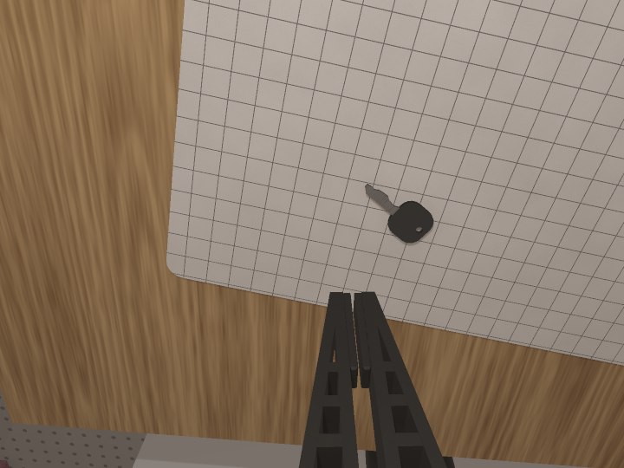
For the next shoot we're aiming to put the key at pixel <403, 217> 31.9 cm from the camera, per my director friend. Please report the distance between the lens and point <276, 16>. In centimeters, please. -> 22.7 cm
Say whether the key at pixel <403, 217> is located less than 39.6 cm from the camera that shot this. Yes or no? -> Yes
